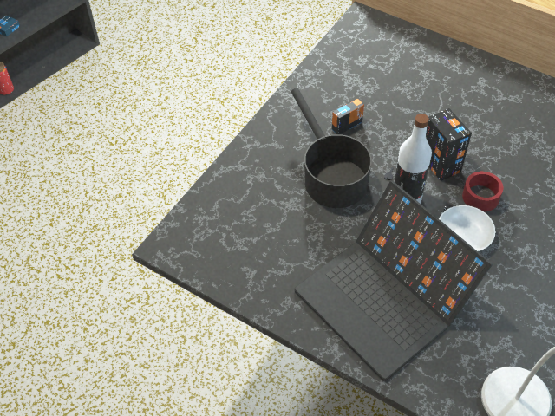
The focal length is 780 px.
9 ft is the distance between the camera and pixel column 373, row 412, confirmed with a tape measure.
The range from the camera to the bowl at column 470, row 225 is 7 ft.
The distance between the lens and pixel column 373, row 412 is 9 ft.
